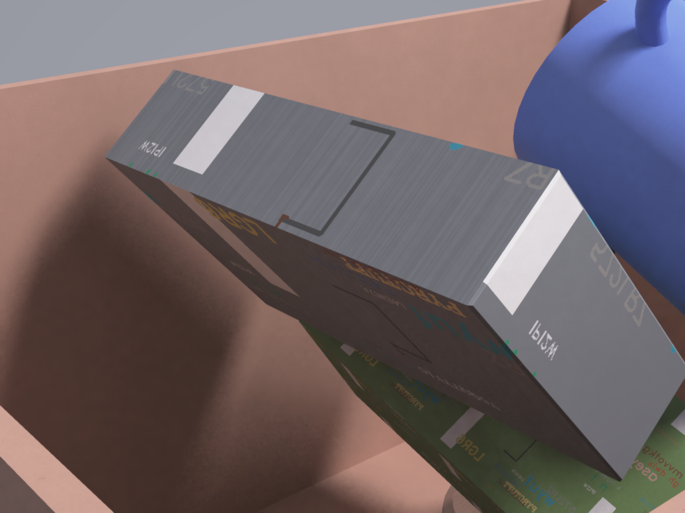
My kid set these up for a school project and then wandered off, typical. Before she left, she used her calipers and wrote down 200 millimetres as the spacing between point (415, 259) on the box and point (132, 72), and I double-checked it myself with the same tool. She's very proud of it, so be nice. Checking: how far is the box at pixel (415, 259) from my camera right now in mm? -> 292
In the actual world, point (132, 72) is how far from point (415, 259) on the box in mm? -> 200
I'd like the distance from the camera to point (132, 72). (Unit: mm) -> 443
